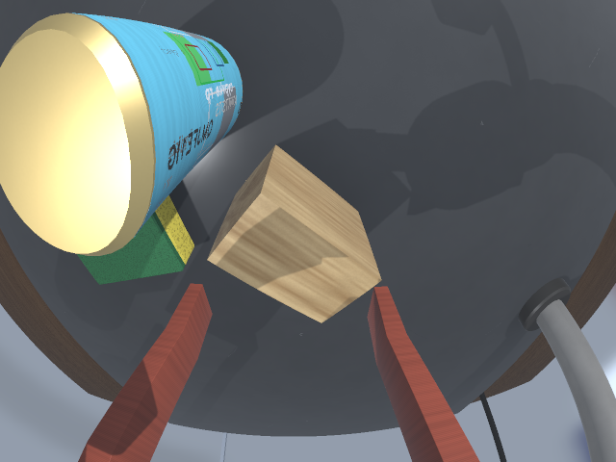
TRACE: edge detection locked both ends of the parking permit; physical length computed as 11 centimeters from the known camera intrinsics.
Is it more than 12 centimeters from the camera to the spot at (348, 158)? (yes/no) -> yes
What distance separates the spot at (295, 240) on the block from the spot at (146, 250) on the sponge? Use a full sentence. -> Taking depth into account, the spot at (295, 240) on the block and the spot at (146, 250) on the sponge are 12 centimeters apart.
